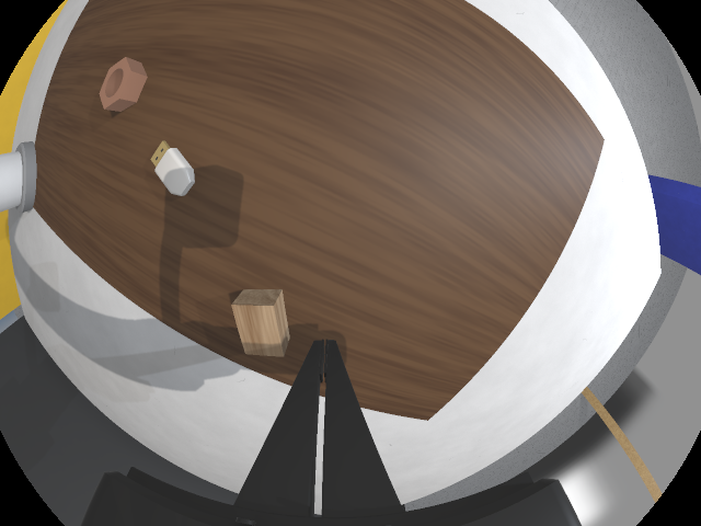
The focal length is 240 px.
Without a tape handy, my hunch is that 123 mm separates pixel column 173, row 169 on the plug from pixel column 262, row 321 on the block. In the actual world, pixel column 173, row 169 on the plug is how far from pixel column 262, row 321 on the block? 97 mm
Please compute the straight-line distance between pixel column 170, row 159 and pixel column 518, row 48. 219 mm
